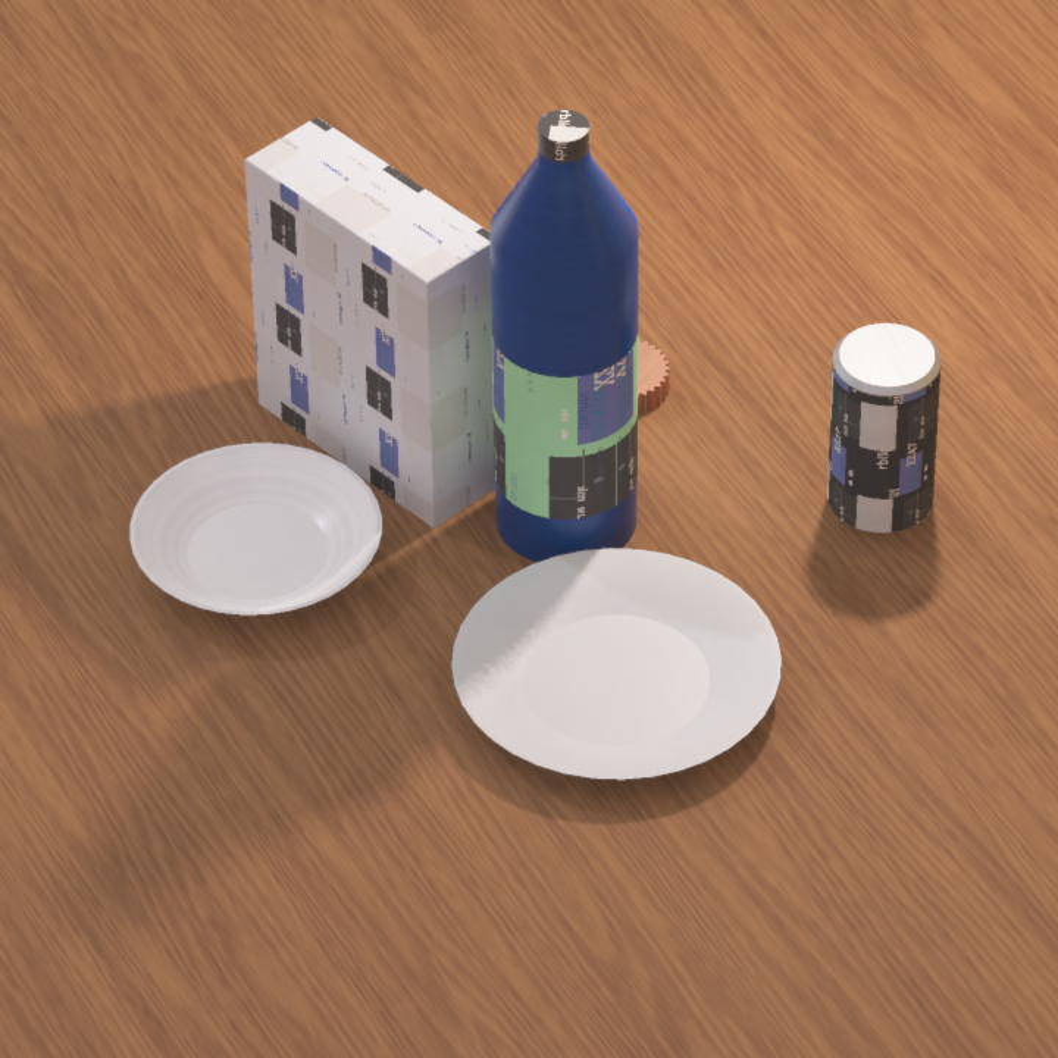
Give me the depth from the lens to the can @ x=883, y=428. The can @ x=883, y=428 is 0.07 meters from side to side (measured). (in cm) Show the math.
Actual size = 7.0 cm (from the question)
Edge pixels: (831, 426), (937, 430)
Apparent size = √((937 − 831)² + (430 − 426)²) = 106 px
Focal length ≈ 5370 px
Depth = focal length × actual size / apparent size = 5370 × 7.0 / 106 = 354.6 cm
